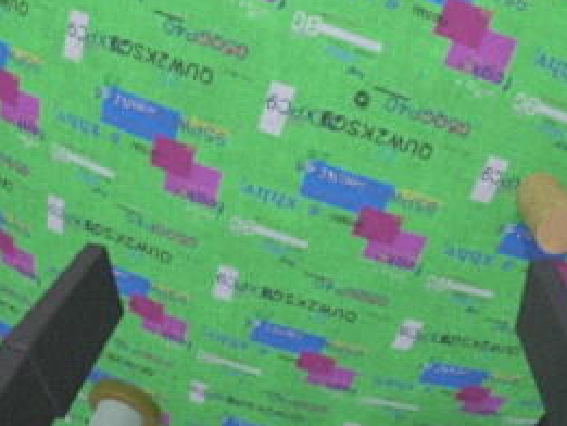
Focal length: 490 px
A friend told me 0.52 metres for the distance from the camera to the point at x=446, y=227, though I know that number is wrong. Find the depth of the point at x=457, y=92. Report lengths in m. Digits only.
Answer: 0.324
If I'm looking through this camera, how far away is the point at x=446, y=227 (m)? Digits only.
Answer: 0.379
